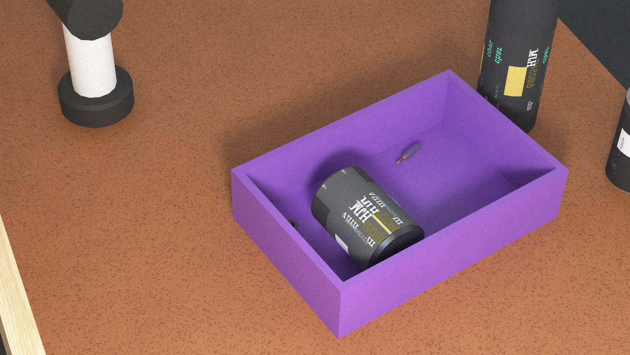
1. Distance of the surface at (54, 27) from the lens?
148.9 centimetres
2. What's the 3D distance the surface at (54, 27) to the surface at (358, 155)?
46.2 centimetres
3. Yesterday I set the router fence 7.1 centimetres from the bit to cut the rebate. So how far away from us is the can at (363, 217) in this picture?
116.5 centimetres
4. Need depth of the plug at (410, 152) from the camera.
132.1 centimetres
